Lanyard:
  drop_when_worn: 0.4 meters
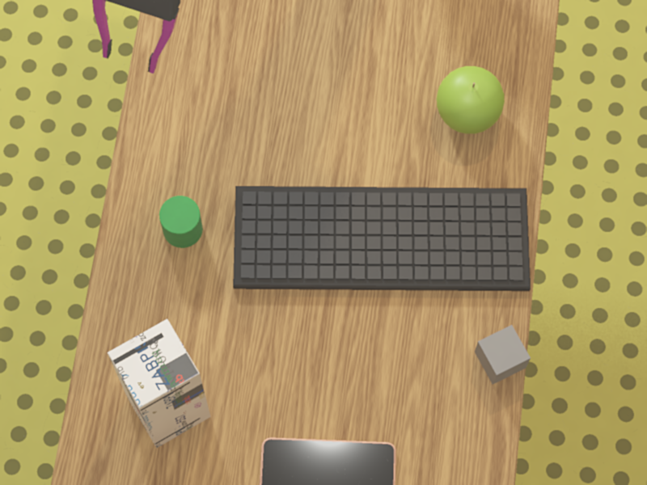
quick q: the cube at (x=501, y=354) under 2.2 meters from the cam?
yes
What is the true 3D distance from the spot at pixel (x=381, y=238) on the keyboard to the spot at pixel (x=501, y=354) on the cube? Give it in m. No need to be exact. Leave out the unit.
0.2
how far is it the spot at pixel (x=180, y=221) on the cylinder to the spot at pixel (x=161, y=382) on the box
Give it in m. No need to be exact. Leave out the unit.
0.3
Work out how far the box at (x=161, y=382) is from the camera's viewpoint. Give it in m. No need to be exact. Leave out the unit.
1.7
